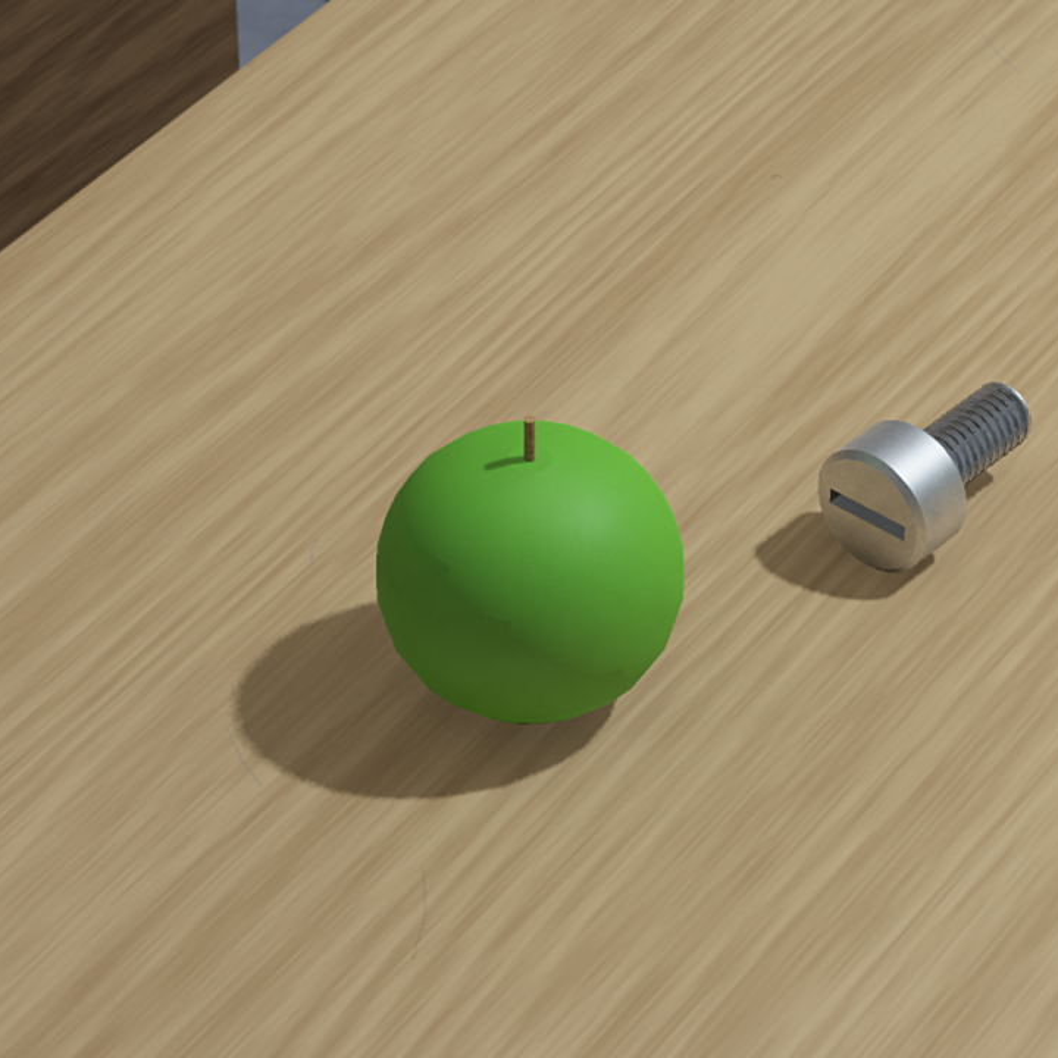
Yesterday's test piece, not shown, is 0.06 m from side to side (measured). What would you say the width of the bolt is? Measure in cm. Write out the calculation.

Depth ≈ 101.6 cm
Endpoints: (893, 420), (965, 516)
Apparent size = √((965 - 893)² + (516 - 420)²) = 120 px
Focal length ≈ 4660 px
True size = depth × apparent size / focal length = 101.6 × 120 / 4660 = 2.6 cm
